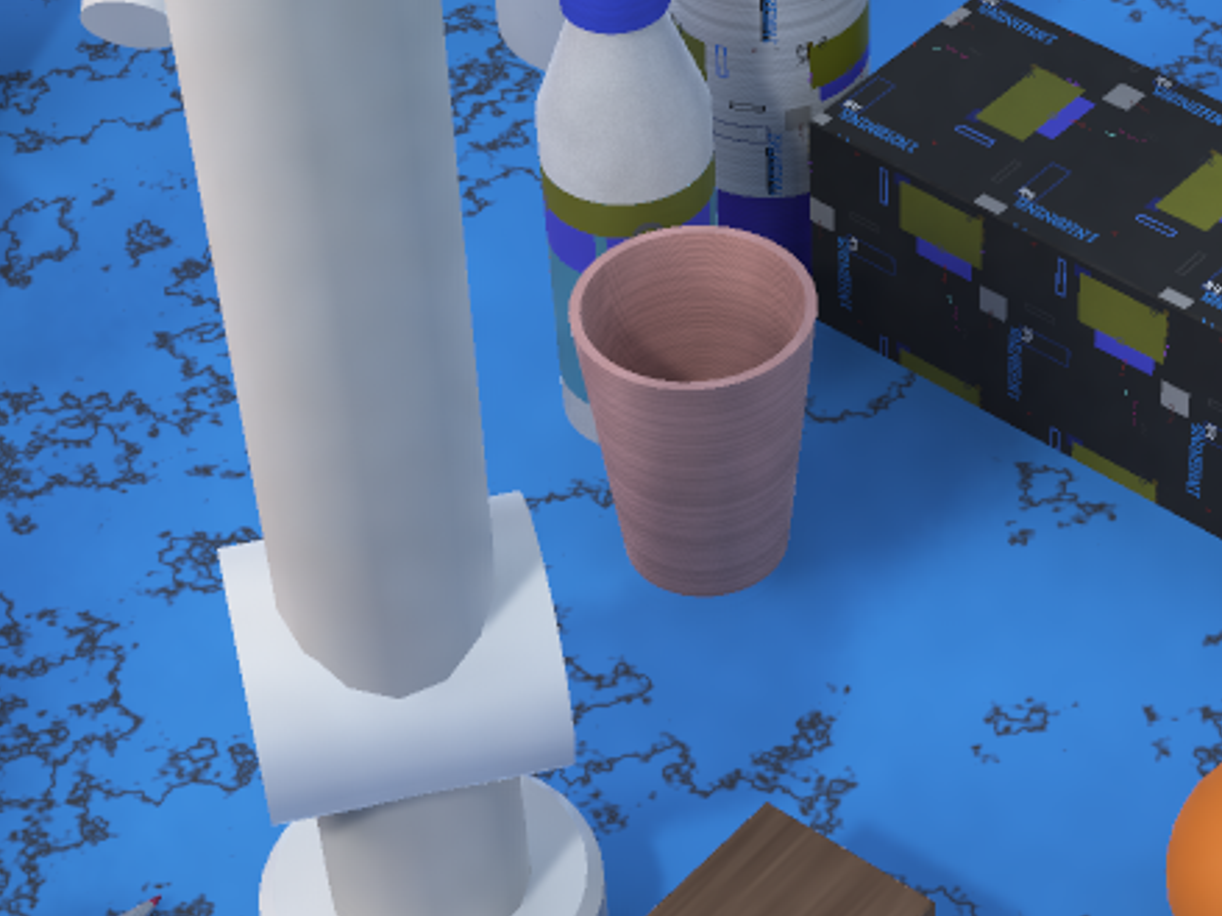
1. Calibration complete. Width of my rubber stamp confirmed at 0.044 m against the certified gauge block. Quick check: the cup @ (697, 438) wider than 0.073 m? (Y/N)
N
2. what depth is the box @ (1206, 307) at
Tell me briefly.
0.97 m, roughly.
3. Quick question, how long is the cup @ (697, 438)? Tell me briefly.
Somewhere around 0.101 m.
